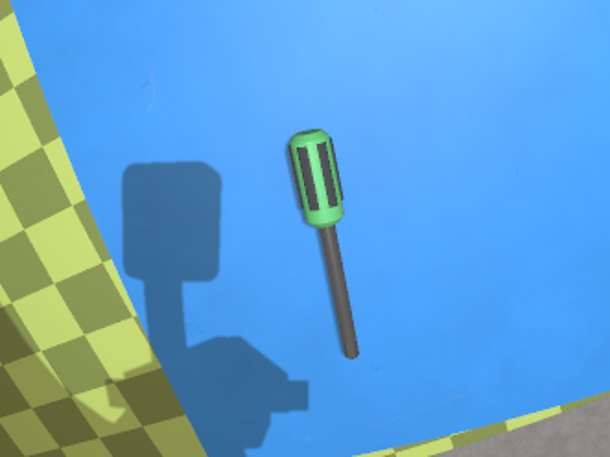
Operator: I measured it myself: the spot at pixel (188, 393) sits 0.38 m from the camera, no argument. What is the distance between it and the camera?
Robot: 0.38 m
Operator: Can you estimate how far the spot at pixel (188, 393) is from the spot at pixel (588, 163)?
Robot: 0.299 m
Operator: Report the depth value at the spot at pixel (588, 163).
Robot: 0.312 m
